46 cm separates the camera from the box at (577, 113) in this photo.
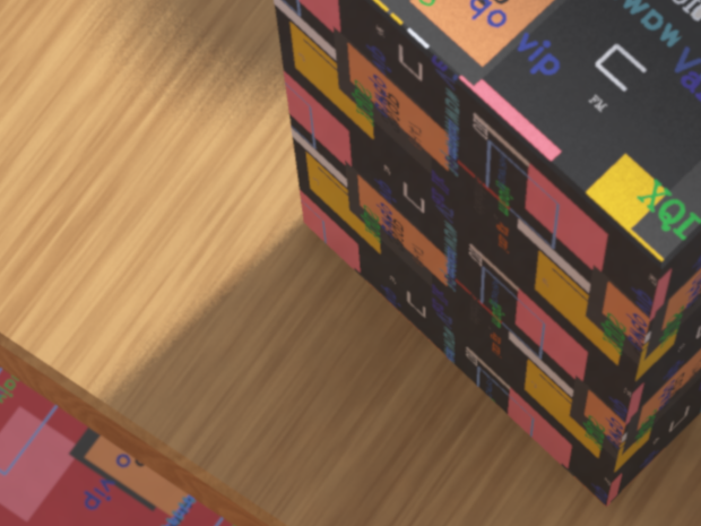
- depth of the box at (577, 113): 46 cm
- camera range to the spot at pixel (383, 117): 51 cm
